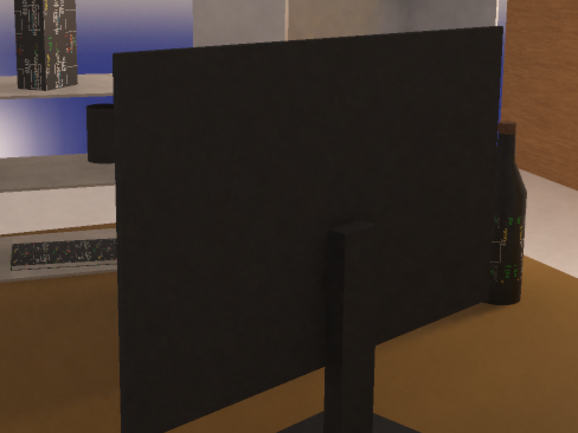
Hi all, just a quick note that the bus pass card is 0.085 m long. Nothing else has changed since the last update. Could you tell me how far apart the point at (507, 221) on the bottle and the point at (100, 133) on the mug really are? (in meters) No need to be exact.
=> Around 0.78 m
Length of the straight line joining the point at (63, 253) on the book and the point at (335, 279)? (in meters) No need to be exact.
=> Around 0.93 m
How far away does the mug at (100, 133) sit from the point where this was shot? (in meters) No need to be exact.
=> Around 1.94 m
